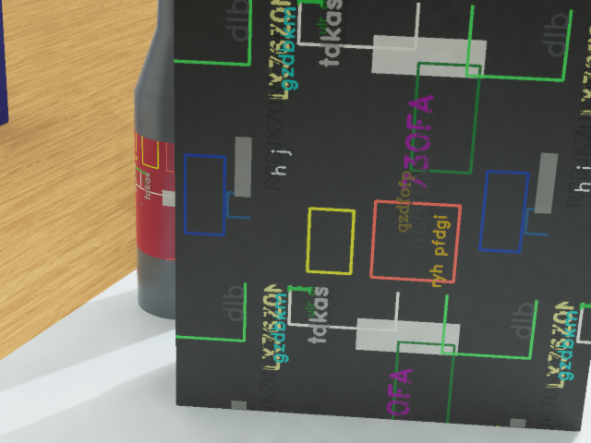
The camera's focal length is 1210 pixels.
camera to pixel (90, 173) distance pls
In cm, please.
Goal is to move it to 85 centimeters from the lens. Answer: 305
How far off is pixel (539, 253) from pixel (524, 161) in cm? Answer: 5
